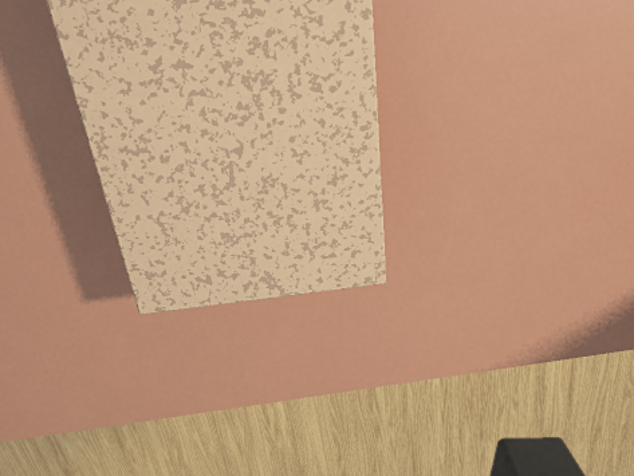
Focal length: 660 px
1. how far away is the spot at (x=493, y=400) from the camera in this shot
Roughly 127.5 cm from the viewpoint.
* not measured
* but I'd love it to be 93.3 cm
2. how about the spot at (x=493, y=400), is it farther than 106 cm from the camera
yes
